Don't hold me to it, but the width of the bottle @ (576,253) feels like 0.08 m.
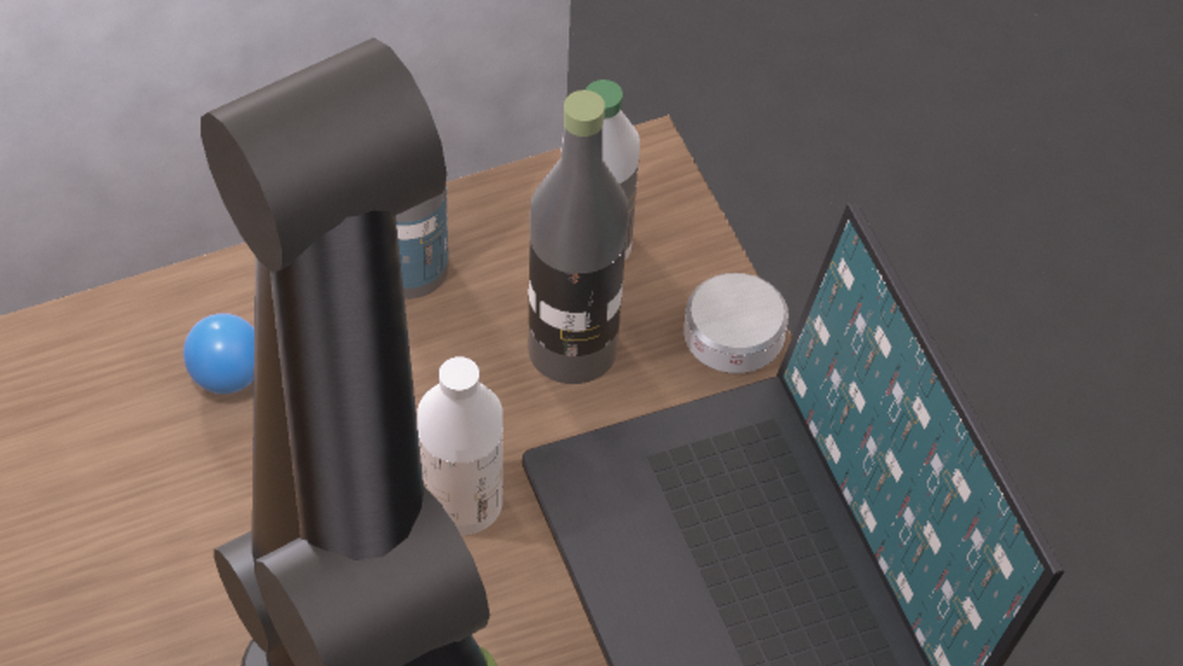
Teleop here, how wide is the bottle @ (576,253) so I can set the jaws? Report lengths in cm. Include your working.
Distance from the camera ≈ 178.7 cm
Opposite edges: (530, 234), (624, 239)
Apparent size = √((624 - 530)² + (239 - 234)²) = 94 px
Focal length ≈ 2300 px
True size = distance from the camera · apparent size / focal length = 178.7 · 94 / 2300 = 7.3 cm
